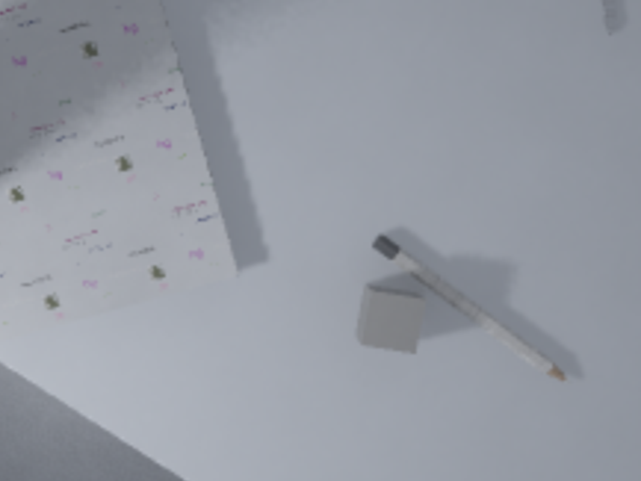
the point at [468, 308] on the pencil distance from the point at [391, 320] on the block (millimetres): 53
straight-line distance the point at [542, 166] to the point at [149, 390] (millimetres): 265
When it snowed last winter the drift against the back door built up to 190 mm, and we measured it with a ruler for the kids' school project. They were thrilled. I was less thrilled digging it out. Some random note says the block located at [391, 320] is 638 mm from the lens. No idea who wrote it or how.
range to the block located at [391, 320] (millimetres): 449
